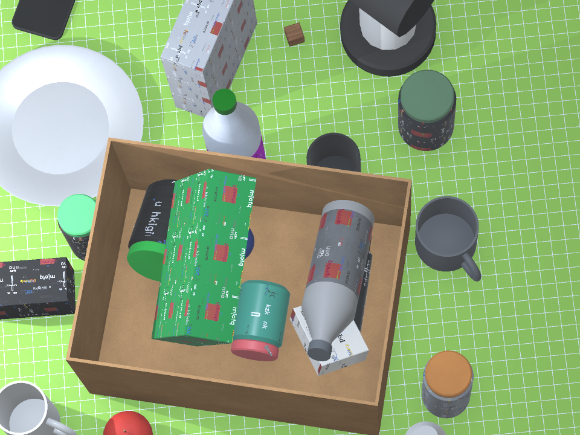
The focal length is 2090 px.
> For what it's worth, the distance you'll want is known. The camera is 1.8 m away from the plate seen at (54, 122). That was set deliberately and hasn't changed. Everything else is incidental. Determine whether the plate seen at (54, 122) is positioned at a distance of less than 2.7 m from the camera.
yes
